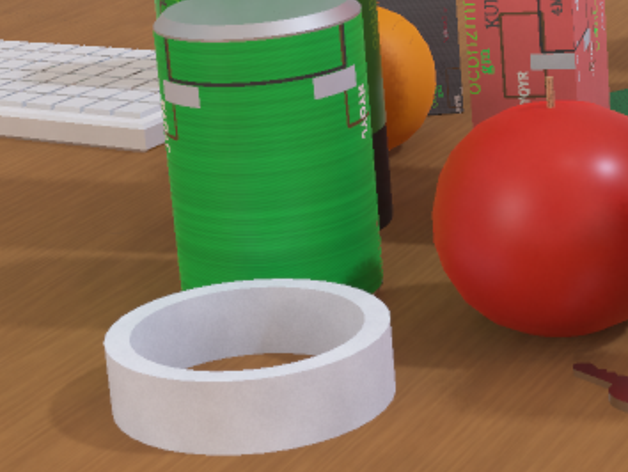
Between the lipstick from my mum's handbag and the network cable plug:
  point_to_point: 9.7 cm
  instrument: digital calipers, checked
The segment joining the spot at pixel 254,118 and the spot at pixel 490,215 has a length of 9 cm.
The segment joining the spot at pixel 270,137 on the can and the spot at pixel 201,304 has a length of 6 cm.
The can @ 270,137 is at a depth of 70 cm.
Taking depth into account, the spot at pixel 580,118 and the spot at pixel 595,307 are 6 cm apart.
